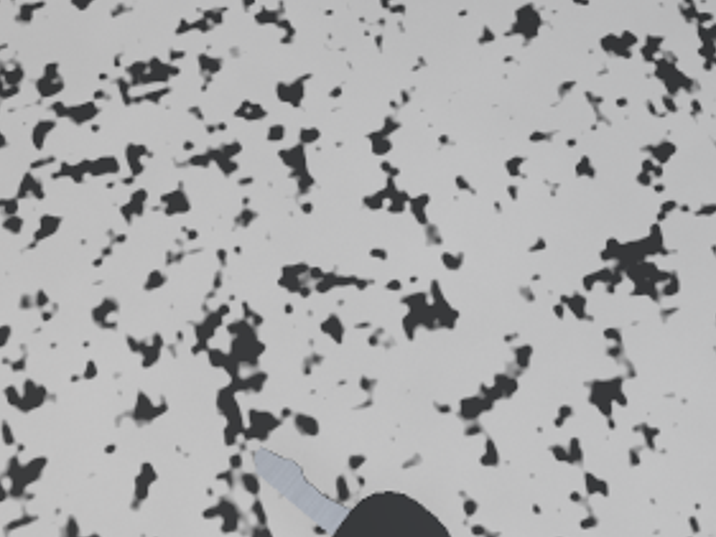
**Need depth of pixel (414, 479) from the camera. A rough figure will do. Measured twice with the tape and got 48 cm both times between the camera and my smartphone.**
19 cm

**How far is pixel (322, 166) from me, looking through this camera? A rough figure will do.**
20 cm

